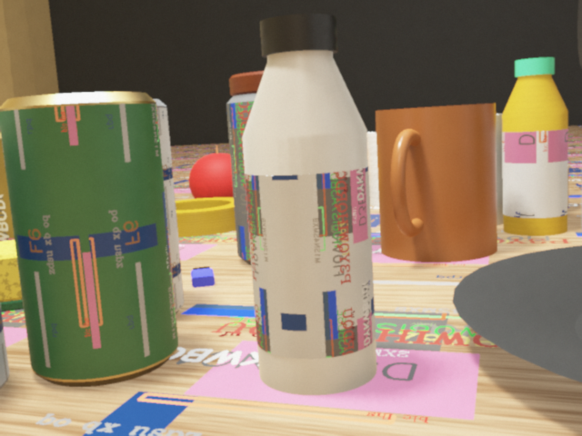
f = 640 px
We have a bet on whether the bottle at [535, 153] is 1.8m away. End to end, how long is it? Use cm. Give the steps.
Depth ~ 51.5 cm
Edges: (535, 58), (535, 235)
Span in the image = 235 - 58 = 177 px
Actual span = depth * span in the image / focal length = 51.5 * 177 / 640 = 14.2 cm
